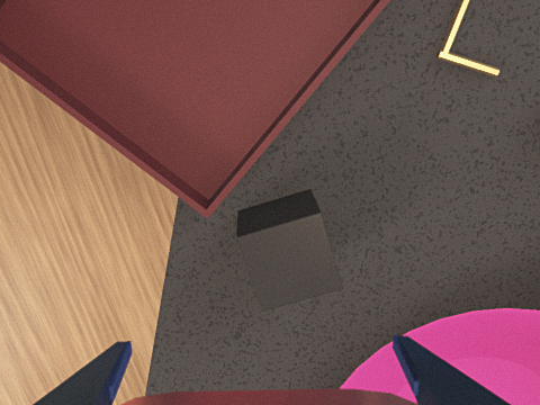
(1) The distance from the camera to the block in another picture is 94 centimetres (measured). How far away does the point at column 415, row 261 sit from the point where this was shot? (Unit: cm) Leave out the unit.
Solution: 28.2
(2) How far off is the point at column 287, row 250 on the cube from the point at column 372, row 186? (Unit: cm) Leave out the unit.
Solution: 6.6
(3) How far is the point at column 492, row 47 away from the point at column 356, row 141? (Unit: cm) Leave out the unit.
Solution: 7.8
